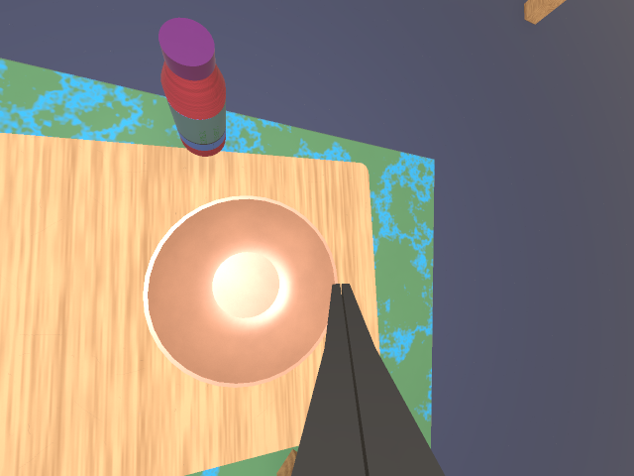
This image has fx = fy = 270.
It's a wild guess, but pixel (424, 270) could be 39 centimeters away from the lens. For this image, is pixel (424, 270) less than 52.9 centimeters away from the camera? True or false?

True.

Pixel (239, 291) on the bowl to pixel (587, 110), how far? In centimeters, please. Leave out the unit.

230.4

